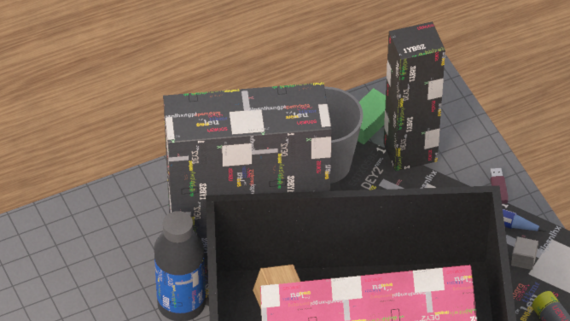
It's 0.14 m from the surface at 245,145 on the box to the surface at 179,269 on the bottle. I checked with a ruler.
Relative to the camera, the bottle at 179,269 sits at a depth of 2.57 m.
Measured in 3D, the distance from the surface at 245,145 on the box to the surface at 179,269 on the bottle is 0.14 m.
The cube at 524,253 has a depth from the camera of 2.66 m.
